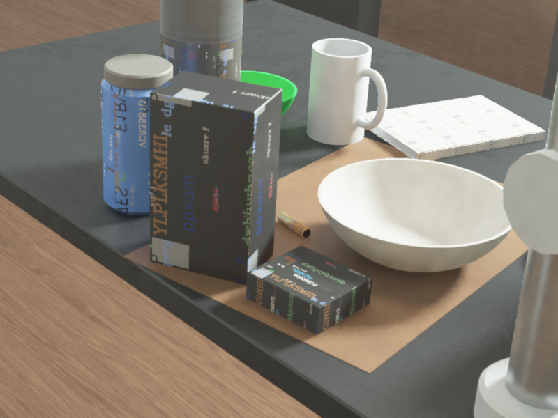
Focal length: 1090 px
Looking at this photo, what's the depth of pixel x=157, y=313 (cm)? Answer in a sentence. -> It's about 257.2 centimeters away.
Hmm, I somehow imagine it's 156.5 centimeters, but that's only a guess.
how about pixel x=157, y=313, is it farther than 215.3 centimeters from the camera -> yes
